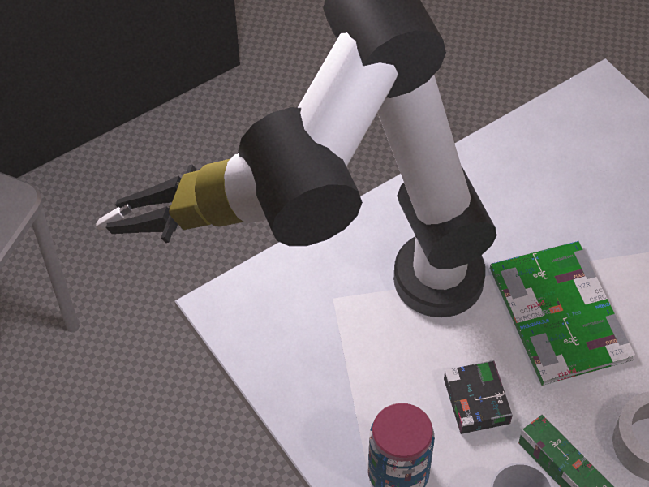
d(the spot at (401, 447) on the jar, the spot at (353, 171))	5 ft
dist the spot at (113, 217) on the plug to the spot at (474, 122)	6 ft
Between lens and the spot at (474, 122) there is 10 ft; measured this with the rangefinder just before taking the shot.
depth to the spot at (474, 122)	10 ft
